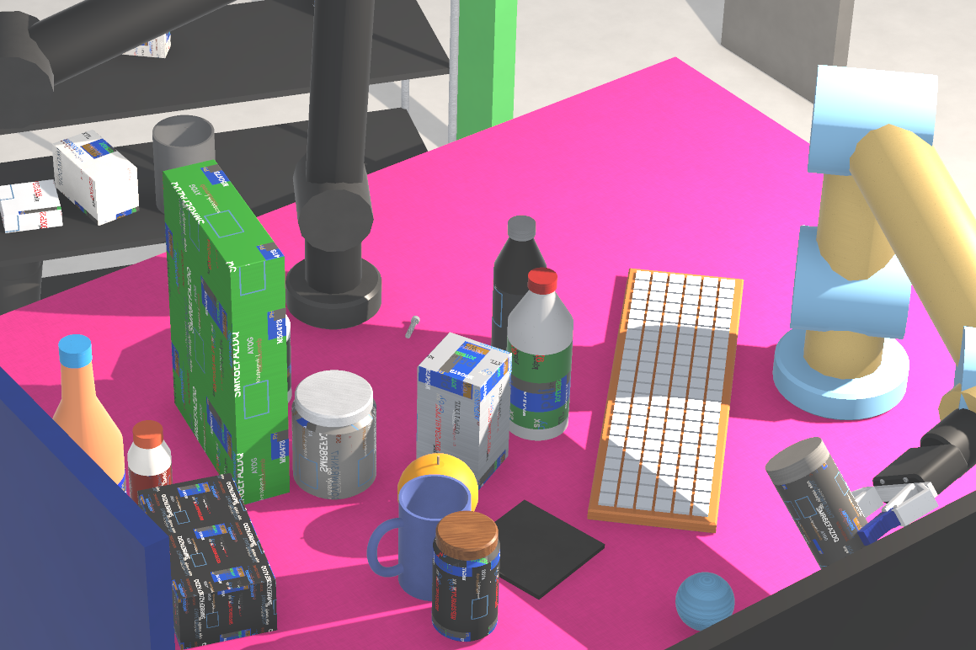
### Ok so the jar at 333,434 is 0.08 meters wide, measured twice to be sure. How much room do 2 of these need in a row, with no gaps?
0.16 meters.

